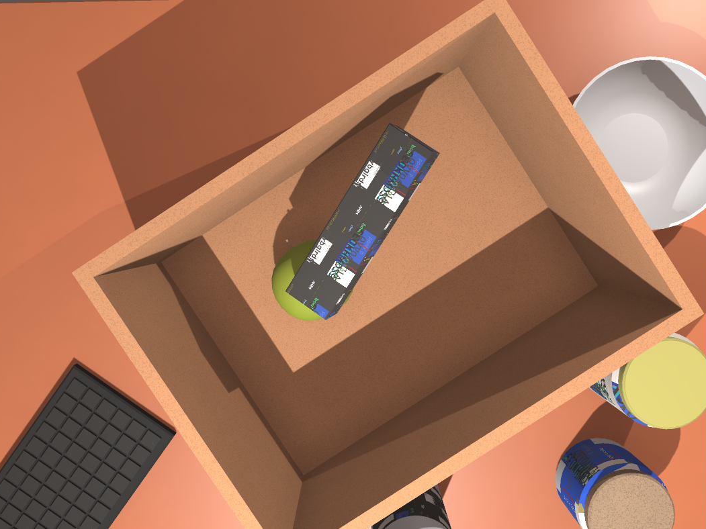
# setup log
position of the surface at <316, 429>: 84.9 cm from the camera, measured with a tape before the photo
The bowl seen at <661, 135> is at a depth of 82.9 cm.
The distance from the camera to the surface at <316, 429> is 84.9 cm.
